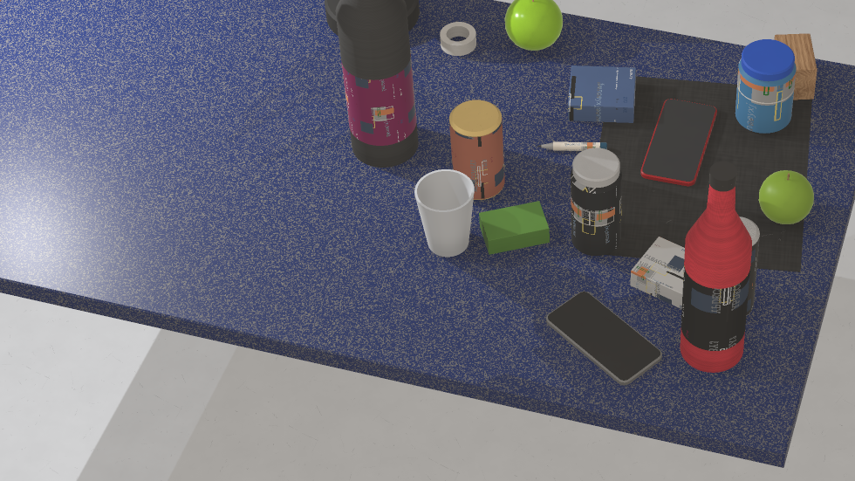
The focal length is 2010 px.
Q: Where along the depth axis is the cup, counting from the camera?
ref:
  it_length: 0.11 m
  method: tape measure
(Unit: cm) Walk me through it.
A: Real size = 11.0 cm (your figure)
Opposite edges: (444, 169), (444, 256)
Size in pixels = 256 − 169 = 87 px
Depth = focal length × real size ÷ size in pixels = 2010 × 11.0 ÷ 87 = 254.1 cm
